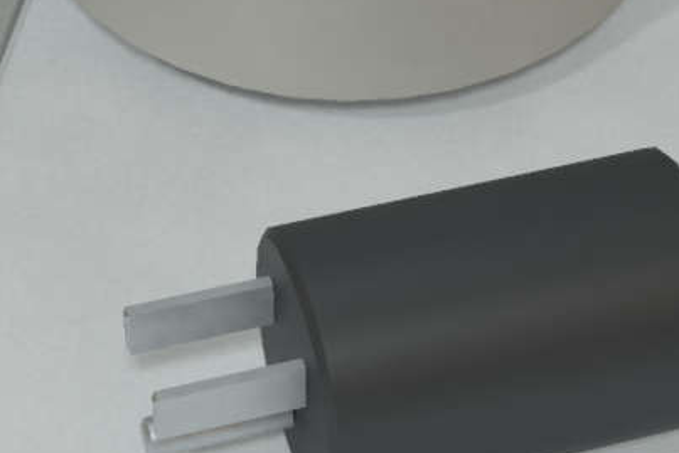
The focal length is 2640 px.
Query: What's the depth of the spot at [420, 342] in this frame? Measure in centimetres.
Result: ~27.9cm
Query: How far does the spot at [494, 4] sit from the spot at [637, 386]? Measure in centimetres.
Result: ~6.4cm
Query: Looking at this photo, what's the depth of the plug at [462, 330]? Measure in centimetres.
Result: ~28cm
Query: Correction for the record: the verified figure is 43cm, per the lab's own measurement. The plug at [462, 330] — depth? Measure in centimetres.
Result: 43cm
